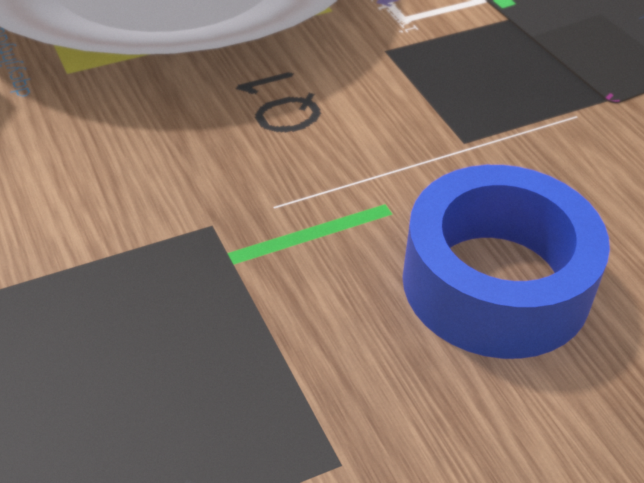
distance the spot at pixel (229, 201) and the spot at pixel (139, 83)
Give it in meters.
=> 0.06
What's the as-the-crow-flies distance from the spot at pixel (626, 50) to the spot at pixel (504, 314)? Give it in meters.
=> 0.139
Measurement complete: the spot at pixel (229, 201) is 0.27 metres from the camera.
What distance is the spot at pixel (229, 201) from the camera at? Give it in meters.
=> 0.27
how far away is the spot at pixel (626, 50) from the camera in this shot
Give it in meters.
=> 0.325
